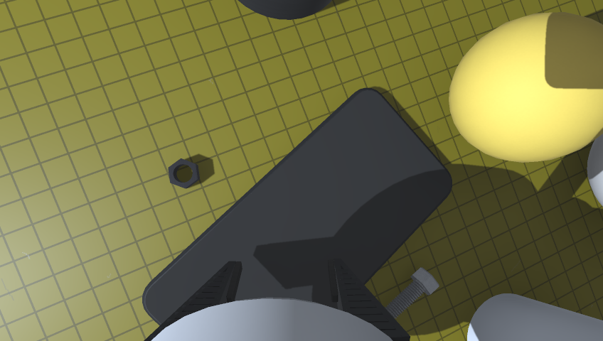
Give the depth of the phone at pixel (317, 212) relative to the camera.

15.6cm

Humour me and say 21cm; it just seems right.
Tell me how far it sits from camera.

15.6cm

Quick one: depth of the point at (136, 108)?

15.2cm

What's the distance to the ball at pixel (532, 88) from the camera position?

12cm

